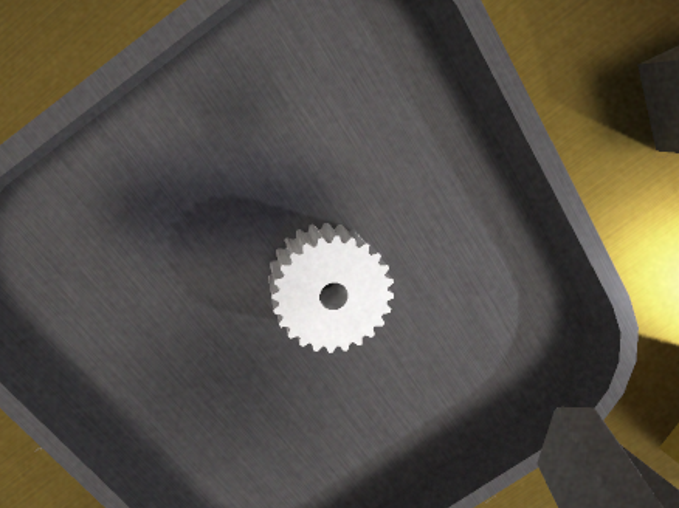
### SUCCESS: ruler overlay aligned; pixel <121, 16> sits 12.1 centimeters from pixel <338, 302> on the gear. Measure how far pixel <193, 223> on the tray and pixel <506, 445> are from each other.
Straight line: 15.9 centimeters.

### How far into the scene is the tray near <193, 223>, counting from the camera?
The camera is 19.1 centimeters from the tray near <193, 223>.

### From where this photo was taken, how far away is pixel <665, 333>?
That's 24.5 centimeters.

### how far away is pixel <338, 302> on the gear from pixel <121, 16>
Using the given value, 12.1 centimeters.

